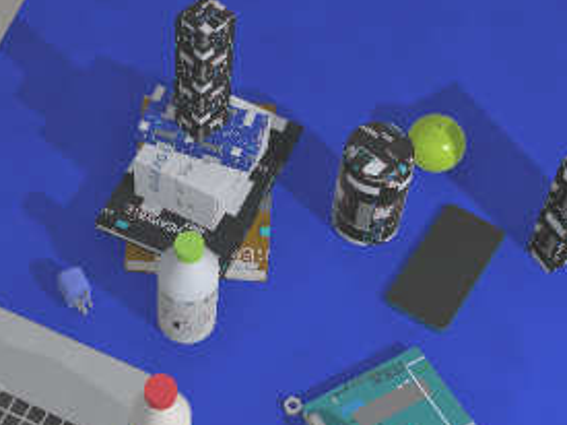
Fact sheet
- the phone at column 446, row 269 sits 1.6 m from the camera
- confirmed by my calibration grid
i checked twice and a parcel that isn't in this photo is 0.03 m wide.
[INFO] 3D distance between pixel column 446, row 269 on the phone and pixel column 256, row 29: 0.41 m
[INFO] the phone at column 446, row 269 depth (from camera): 1.6 m
